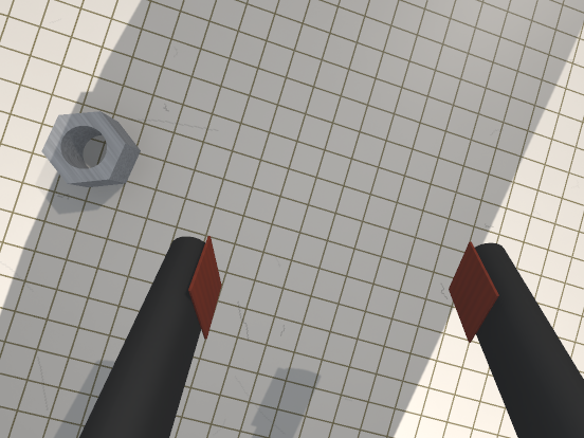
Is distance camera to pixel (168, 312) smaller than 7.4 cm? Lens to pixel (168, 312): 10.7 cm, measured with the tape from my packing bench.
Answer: no
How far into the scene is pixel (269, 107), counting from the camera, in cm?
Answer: 22.9 cm
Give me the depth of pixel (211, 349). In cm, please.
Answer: 22.7 cm
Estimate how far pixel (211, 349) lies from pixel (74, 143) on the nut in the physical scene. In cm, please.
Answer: 15.4 cm
